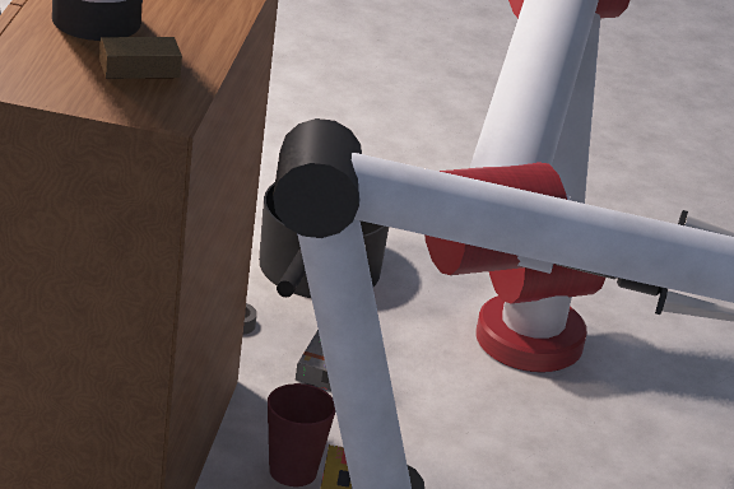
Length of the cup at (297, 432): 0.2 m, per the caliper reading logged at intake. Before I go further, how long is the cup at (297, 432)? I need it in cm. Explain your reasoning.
True size ≈ 20.0 cm (as stated)
Answer: 20.0 cm
